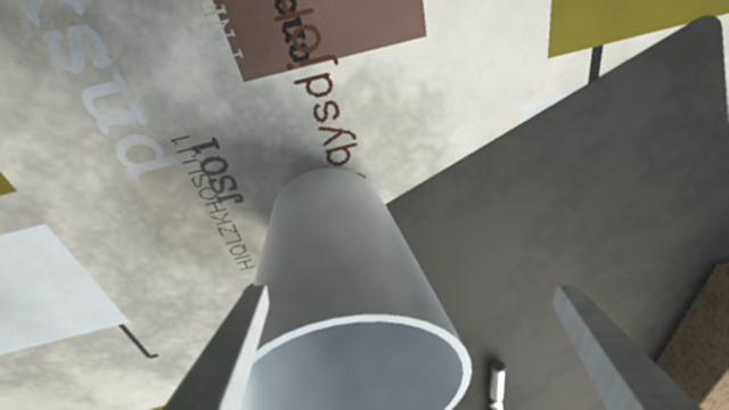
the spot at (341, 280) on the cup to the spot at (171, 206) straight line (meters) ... 0.123
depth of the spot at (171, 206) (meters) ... 0.219
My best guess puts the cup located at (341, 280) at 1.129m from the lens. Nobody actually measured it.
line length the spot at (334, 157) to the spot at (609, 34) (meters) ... 0.142
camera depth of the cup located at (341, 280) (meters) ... 0.141
